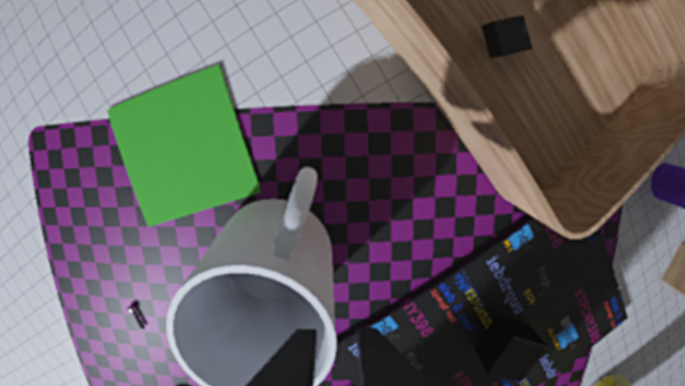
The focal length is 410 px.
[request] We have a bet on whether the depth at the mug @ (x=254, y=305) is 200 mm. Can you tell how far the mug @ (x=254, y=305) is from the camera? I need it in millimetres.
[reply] 275 mm
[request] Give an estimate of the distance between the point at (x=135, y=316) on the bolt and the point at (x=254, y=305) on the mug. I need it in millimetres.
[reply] 105 mm
